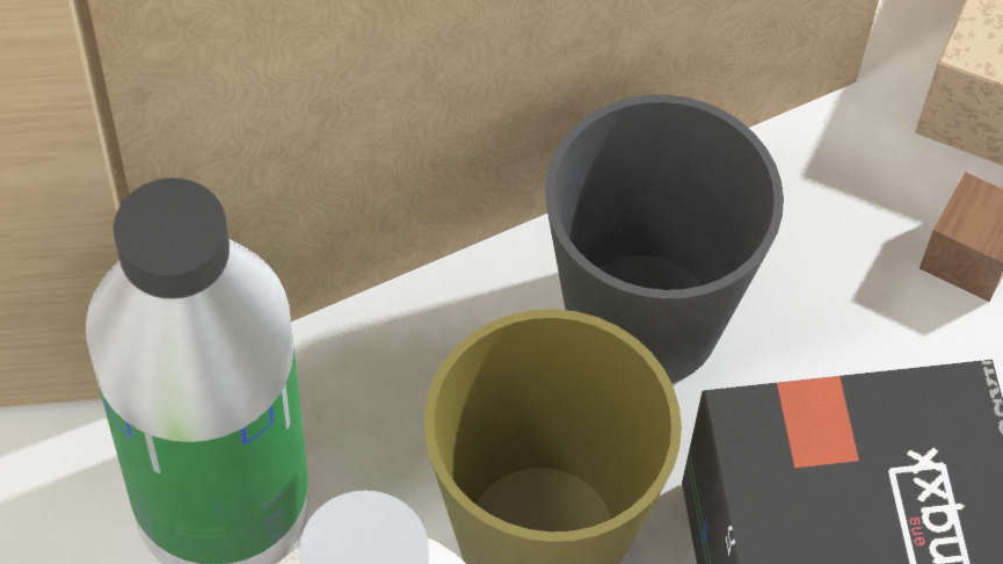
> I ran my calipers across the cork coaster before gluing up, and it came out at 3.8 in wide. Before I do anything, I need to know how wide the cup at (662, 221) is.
2.9 in
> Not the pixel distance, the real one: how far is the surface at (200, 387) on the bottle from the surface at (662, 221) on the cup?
8.5 in
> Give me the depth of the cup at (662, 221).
32 in
